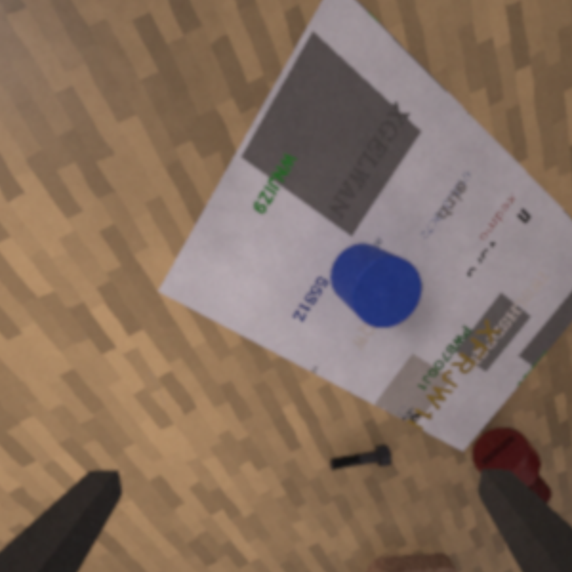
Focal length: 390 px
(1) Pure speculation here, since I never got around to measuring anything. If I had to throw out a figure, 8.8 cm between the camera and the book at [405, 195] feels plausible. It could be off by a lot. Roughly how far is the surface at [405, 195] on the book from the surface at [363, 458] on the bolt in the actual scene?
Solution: 15.9 cm
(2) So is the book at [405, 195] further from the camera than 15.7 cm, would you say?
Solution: Yes
